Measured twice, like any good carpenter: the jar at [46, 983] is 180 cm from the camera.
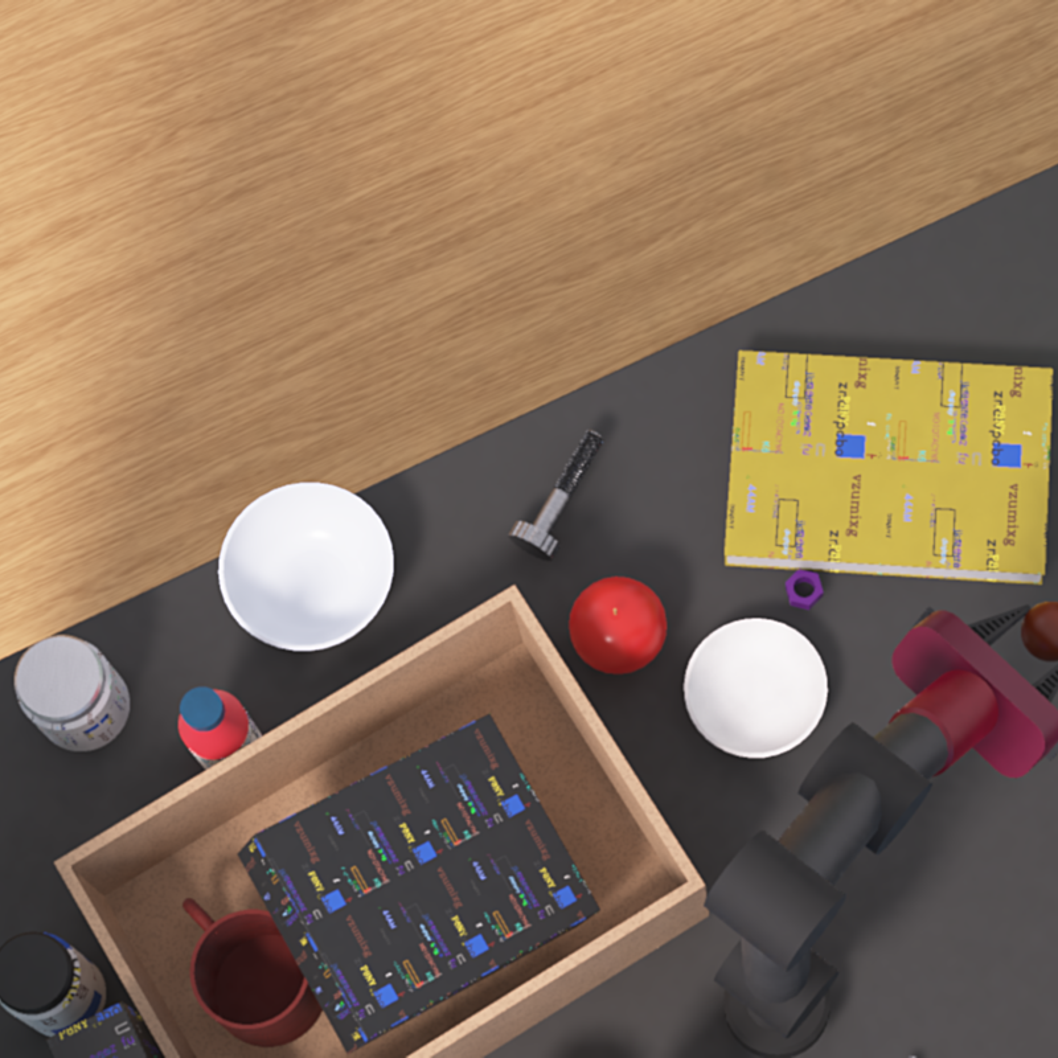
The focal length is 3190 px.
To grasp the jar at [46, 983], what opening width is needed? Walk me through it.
Depth ≈ 180.0 cm (as stated)
Endpoints: (20, 1018), (73, 950)
Size in pixels = √((73 − 20)² + (1018 − 950)²) = 86 px
Actual size = depth × size in pixels ÷ focal length = 180.0 × 86 ÷ 3190 = 4.9 cm
